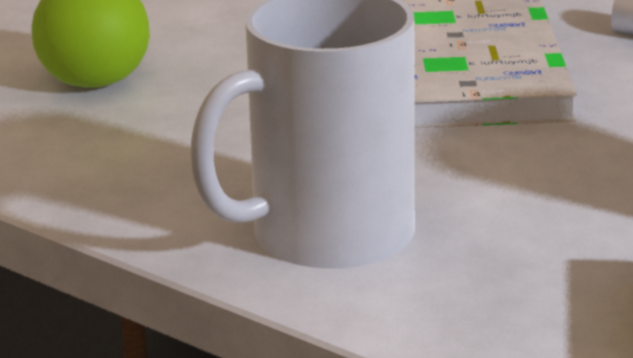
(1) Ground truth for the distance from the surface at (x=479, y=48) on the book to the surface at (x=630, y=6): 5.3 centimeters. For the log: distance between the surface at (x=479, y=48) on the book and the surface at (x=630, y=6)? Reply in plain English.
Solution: Based on your figure, 5.3 centimeters.
